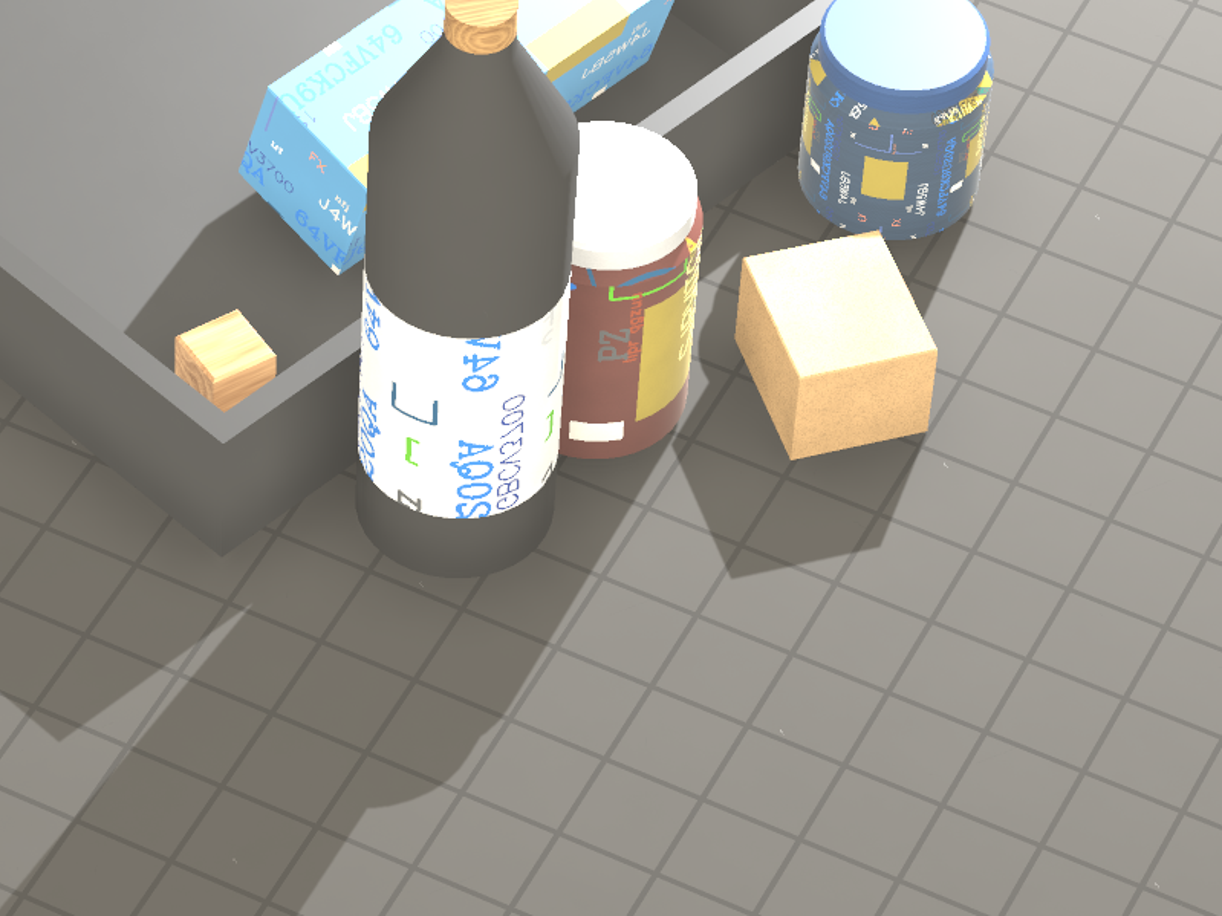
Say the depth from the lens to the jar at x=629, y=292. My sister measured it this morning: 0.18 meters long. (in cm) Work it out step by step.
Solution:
True size ≈ 18.0 cm (from the question)
Opposite edges: (623, 454), (643, 129)
Apparent size = √((643 - 623)² + (454 - 129)²) = 326 px
Focal length ≈ 6540 px
Distance from the camera = focal length × true size / apparent size = 6540 × 18.0 / 326 = 361.1 cm
